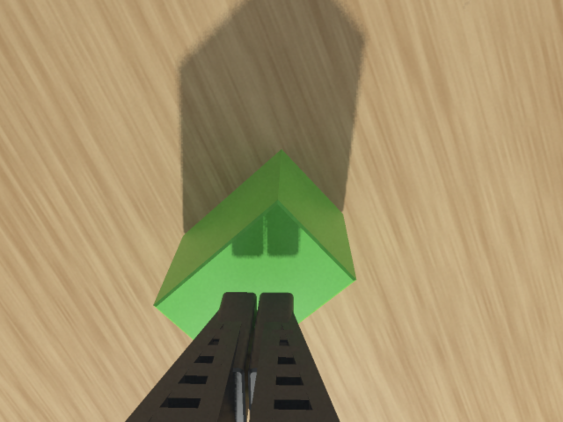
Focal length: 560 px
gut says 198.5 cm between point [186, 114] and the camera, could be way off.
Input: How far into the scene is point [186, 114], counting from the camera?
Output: 16.6 cm.
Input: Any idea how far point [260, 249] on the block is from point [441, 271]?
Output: 7.7 cm.
